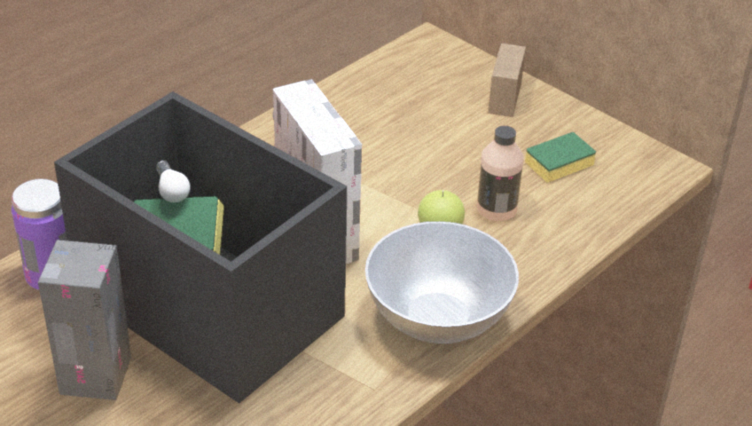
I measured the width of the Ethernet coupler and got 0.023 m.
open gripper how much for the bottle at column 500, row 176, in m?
0.06 m

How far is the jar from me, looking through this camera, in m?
1.65 m

